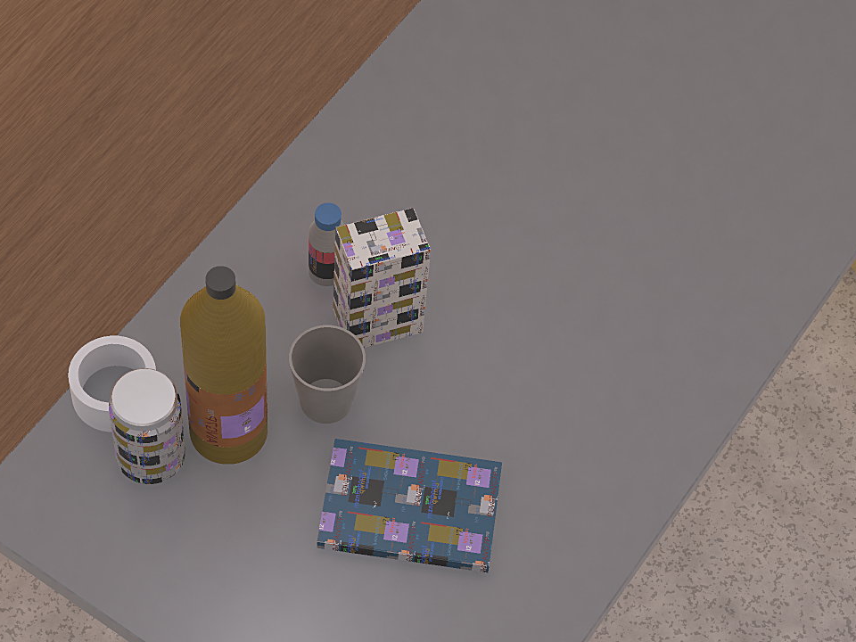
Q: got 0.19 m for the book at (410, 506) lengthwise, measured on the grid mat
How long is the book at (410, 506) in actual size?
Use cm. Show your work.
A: Physical size ≈ 19.0 cm (as stated)
No estimate is needed, so the answer is 19.0 cm.
